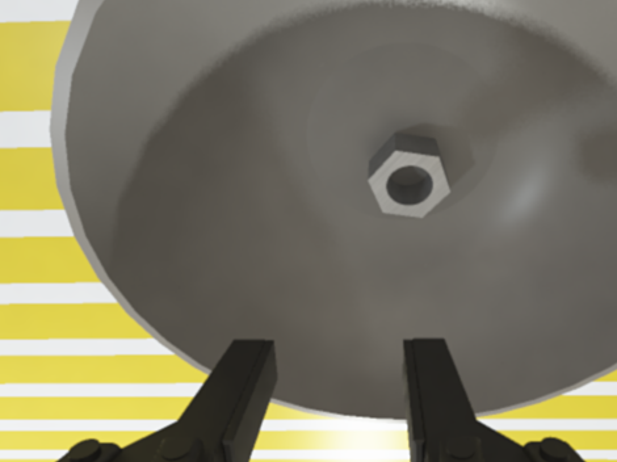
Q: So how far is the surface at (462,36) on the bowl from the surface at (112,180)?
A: approximately 10.9 cm
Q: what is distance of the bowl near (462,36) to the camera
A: approximately 13.9 cm
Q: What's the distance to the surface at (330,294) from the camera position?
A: approximately 19 cm
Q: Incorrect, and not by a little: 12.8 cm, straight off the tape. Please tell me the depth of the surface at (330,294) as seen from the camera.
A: 12.8 cm
